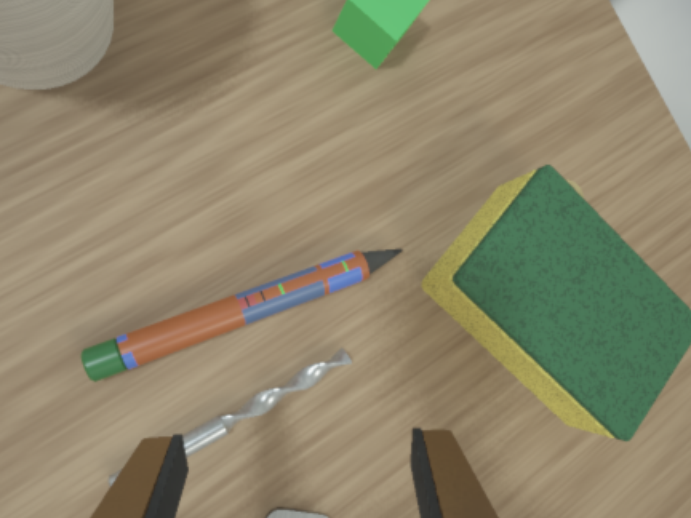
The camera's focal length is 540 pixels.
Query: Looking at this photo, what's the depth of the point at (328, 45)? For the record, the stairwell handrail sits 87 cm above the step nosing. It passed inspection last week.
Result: That's 23 cm.
